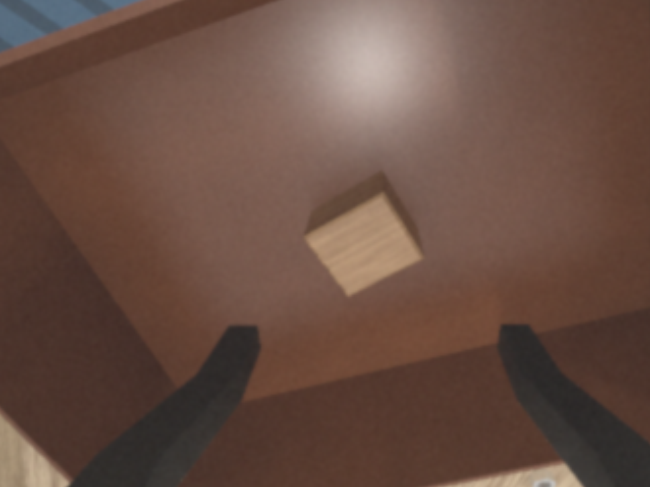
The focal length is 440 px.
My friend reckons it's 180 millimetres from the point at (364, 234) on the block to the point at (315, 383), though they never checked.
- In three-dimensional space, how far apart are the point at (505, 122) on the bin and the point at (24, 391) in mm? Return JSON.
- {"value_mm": 243}
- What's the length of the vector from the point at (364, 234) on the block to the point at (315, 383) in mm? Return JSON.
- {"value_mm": 132}
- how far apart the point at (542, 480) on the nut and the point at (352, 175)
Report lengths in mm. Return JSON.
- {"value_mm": 268}
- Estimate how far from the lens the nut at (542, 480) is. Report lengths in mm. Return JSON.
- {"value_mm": 300}
